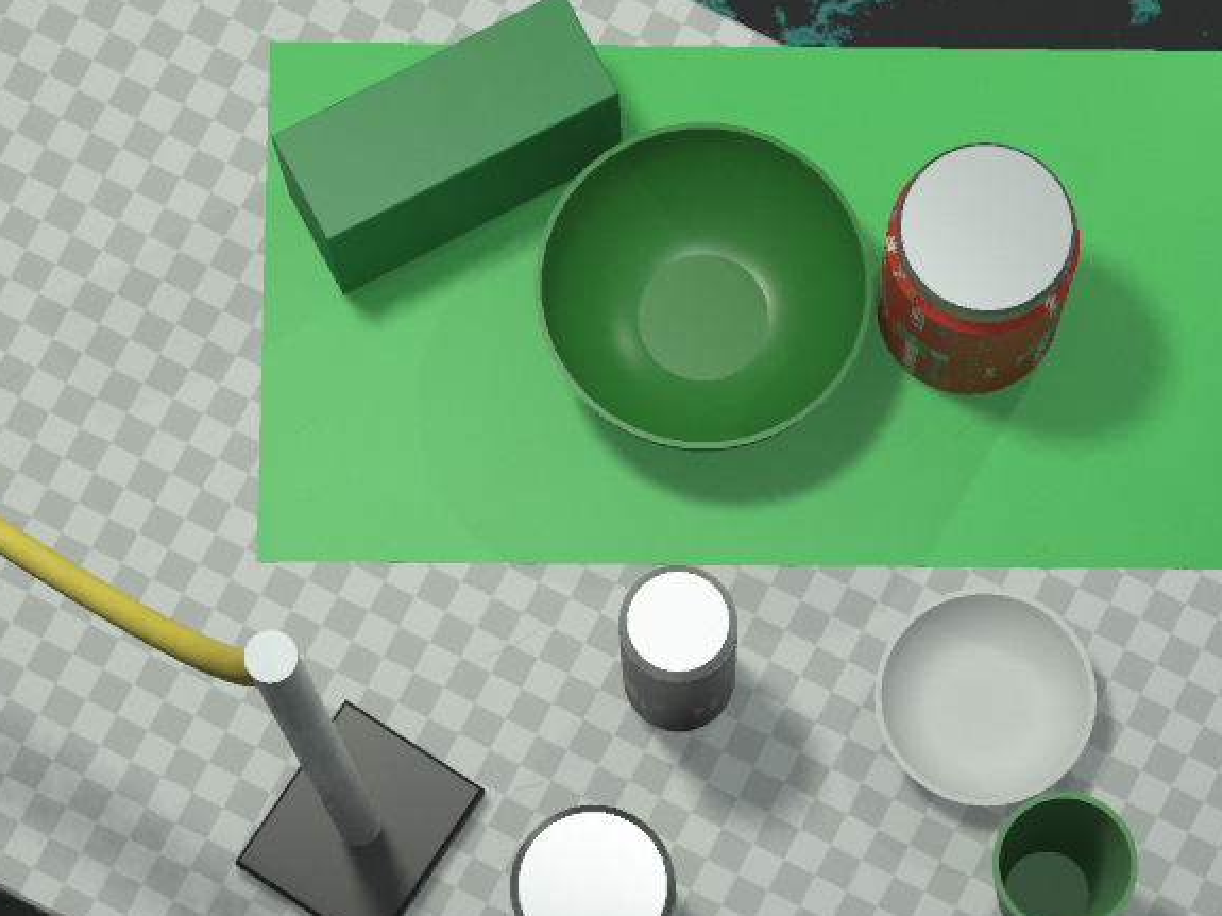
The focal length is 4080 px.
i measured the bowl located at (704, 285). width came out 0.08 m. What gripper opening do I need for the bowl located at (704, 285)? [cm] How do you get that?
Physical size = 8.0 cm (as stated)
There's nothing to calculate: the width is 8.0 cm.
